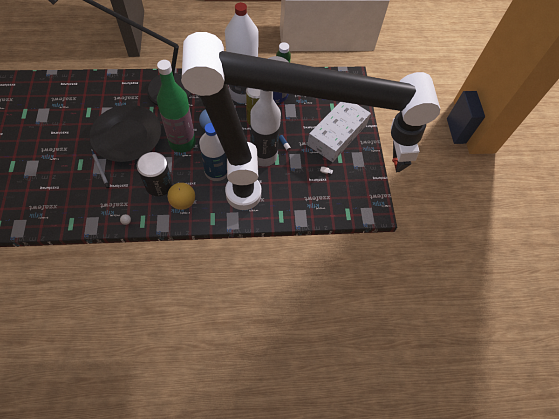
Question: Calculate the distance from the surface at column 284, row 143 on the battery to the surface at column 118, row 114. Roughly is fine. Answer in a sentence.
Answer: They're about 0.49 m apart.

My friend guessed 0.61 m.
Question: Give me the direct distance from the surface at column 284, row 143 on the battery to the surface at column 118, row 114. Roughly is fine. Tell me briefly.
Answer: Estimated: 0.49 m.

